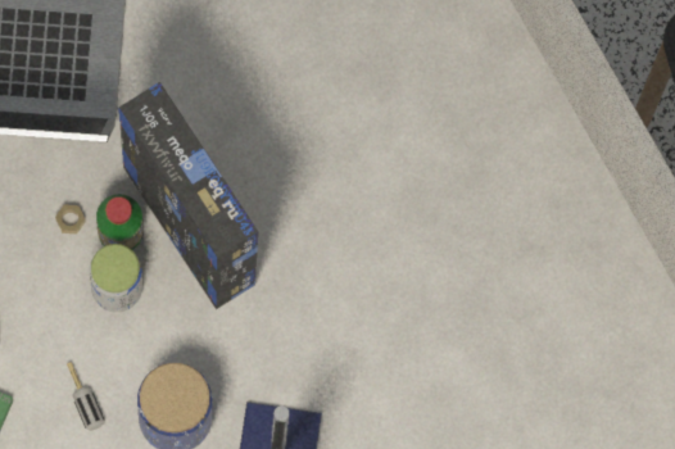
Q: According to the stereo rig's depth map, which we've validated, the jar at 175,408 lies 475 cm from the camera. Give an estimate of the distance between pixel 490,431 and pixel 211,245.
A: ~48 cm
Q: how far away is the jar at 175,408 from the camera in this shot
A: 475 cm
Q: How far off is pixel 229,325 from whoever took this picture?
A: ~492 cm
